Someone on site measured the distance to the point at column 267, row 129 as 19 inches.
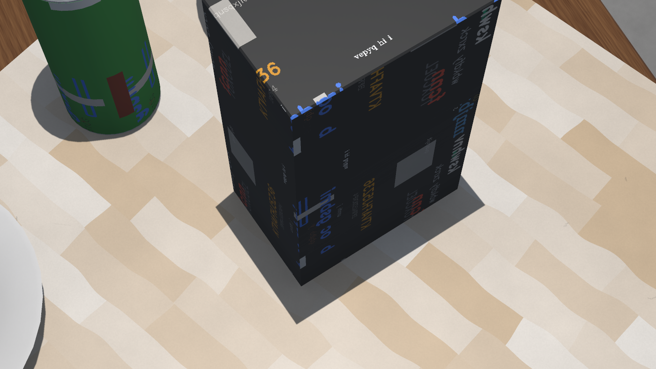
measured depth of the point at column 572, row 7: 27 inches.
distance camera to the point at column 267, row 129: 19 inches.
